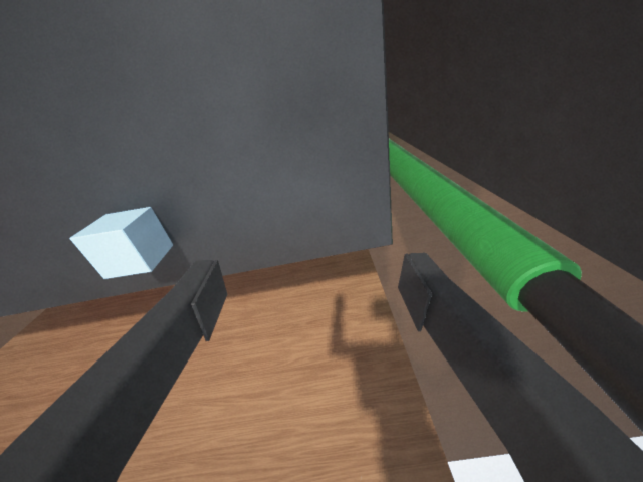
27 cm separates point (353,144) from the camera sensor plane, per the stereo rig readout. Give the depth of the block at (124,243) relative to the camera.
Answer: 25.8 cm.
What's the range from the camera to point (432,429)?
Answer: 35.3 cm.
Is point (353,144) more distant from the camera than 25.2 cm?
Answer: Yes.
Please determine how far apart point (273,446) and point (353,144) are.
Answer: 44.2 cm.
